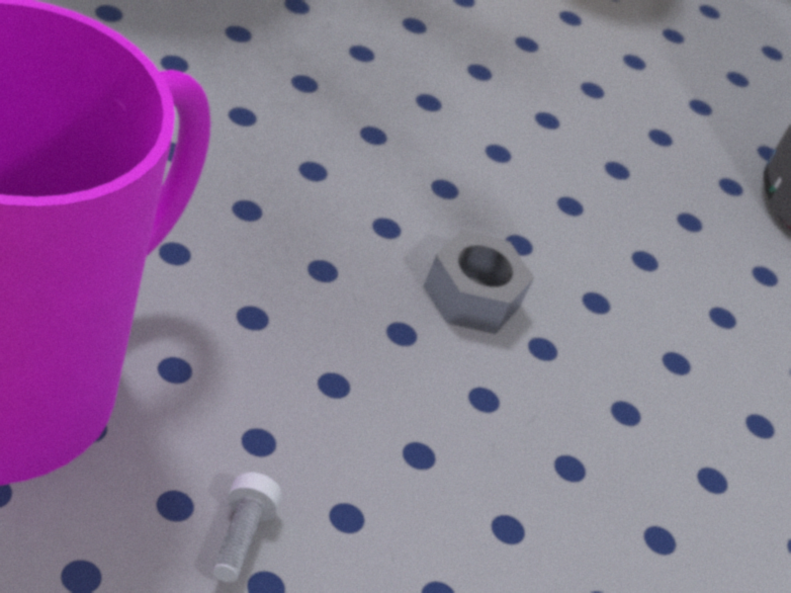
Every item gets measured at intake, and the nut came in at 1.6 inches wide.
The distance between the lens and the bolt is 19.5 inches.
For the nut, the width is 1.6 inches.
